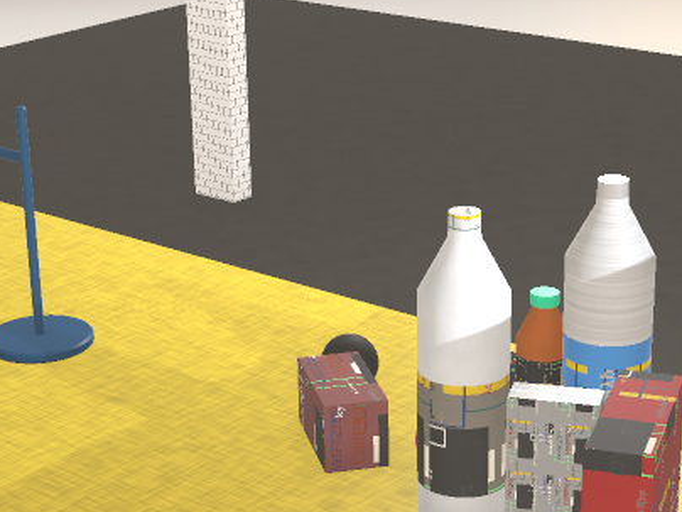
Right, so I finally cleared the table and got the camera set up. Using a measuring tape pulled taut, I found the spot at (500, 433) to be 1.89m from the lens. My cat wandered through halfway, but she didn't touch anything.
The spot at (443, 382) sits 1.86m from the camera.
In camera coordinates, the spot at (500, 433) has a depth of 1.89m.
